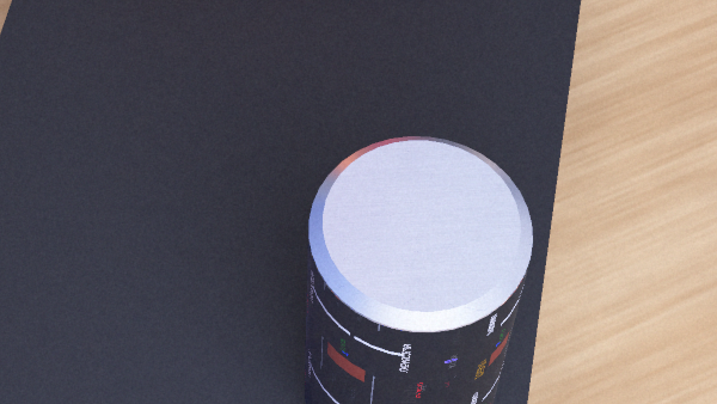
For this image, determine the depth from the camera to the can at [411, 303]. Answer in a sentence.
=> The distance from the camera to the can at [411, 303] is 487 mm.
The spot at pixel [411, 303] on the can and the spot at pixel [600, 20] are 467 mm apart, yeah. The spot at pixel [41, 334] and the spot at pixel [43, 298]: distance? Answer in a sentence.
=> From the spot at pixel [41, 334] to the spot at pixel [43, 298] it is 15 mm.
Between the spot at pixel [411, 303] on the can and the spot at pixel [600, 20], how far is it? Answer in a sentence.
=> The vector from the spot at pixel [411, 303] on the can to the spot at pixel [600, 20] has a length of 467 mm.
